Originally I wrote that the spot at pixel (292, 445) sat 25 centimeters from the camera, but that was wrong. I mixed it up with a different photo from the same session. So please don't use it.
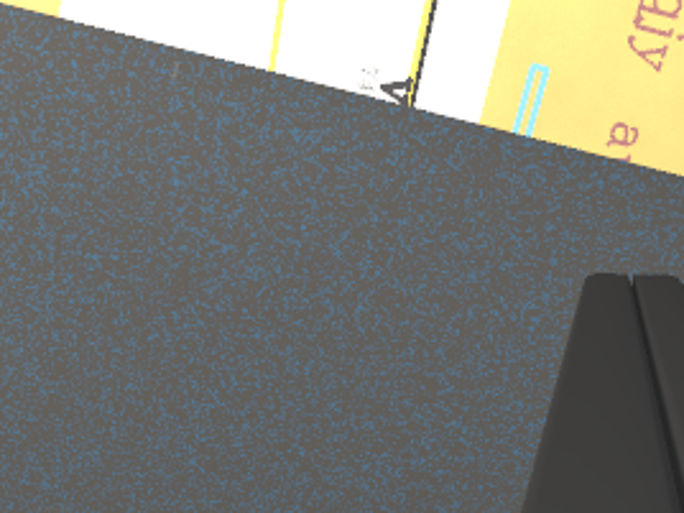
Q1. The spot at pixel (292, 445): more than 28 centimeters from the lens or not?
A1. yes

